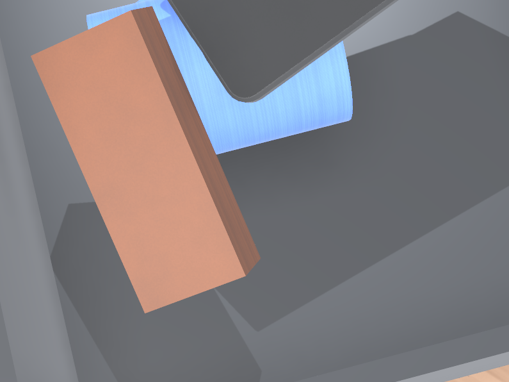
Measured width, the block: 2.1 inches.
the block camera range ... 19.1 inches
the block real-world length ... 4.6 inches
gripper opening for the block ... 2.1 inches
